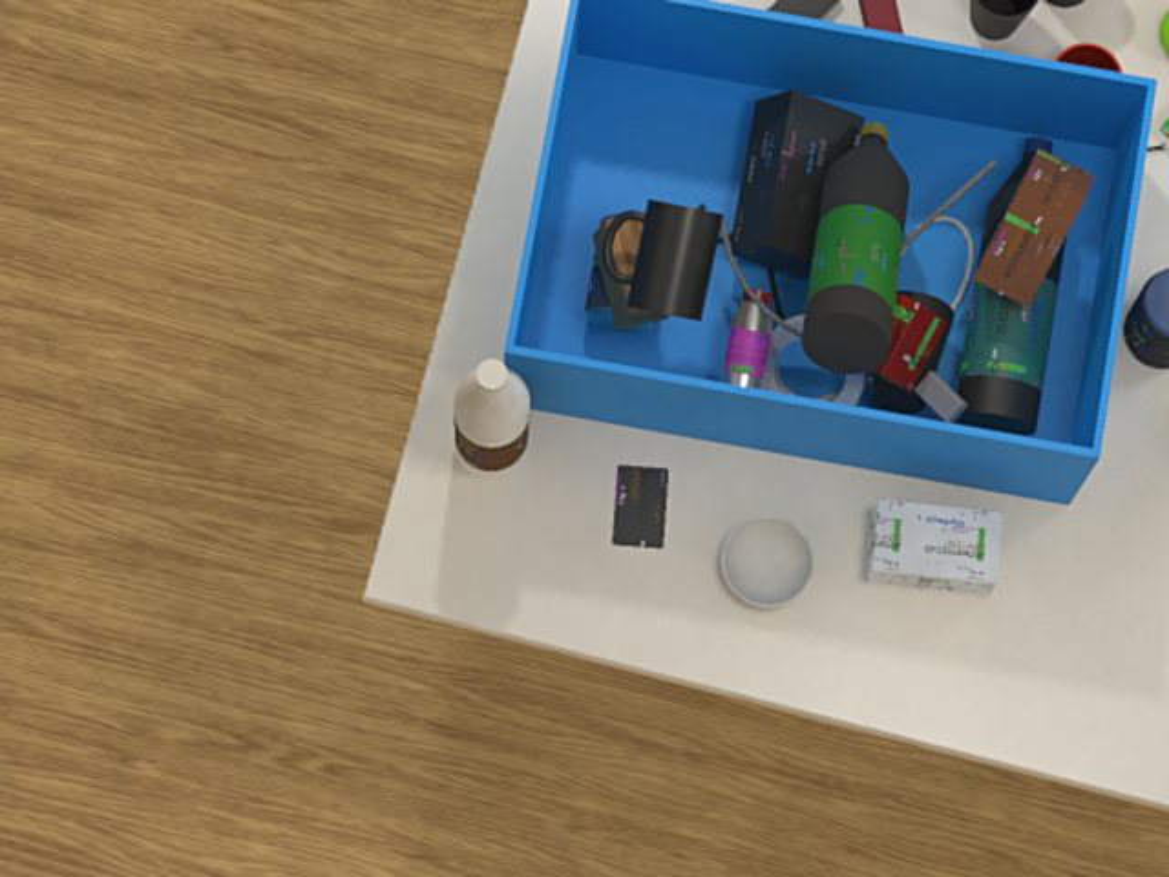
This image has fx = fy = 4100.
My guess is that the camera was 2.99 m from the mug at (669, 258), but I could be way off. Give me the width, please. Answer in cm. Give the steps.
Distance from the camera ≈ 411.0 cm
Opposite edges: (602, 245), (712, 267)
Apparent size = √((712 - 602)² + (267 - 245)²) = 112 px
Real size = distance from the camera × apparent size / focal length = 411.0 × 112 / 4100 = 11.2 cm
